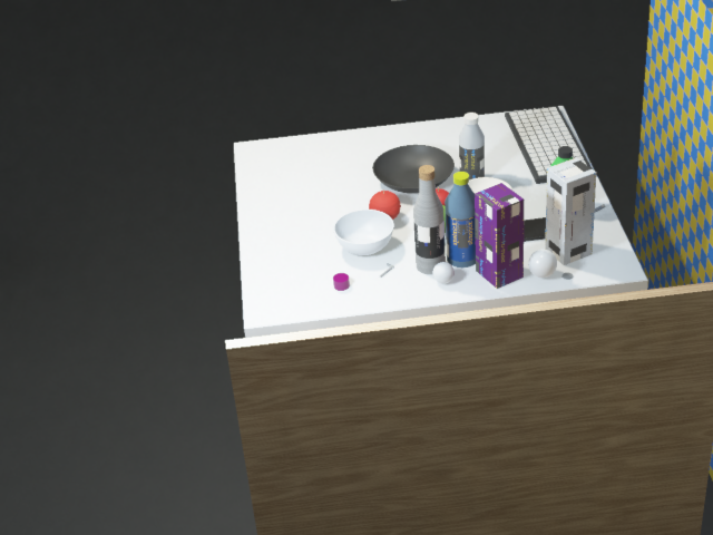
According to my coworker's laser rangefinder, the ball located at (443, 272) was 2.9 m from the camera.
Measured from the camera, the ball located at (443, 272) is 2.9 m away.
